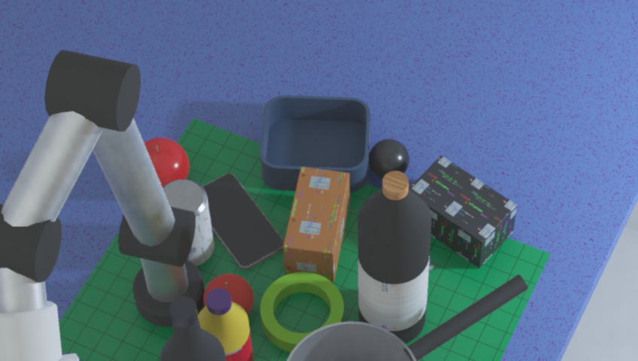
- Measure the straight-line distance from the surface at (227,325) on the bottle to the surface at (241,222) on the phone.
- 0.29 meters
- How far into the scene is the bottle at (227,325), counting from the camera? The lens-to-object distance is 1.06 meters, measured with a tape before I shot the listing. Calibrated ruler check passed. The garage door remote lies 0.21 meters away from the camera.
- 1.06 meters
